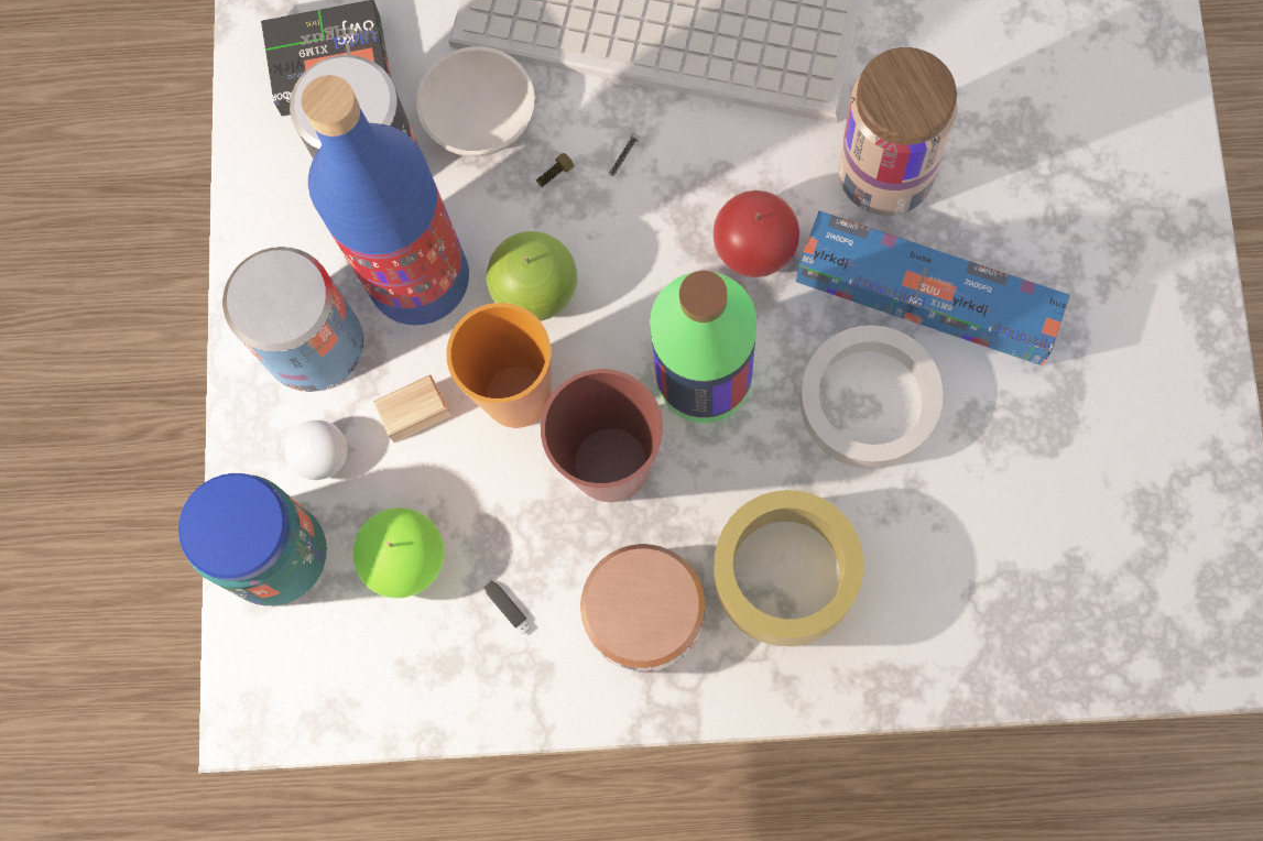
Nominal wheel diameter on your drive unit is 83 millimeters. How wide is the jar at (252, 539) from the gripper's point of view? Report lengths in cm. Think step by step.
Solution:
Distance ~ 107.2 cm
Endpoints: (225, 589), (280, 488)
Apparent span = sqrt((280 - 225)**2 + (589 - 488)**2) = 115 px
Focal length ~ 1660 px
Real span = distance * apparent span / focal length = 107.2 * 115 / 1660 = 7.4 cm
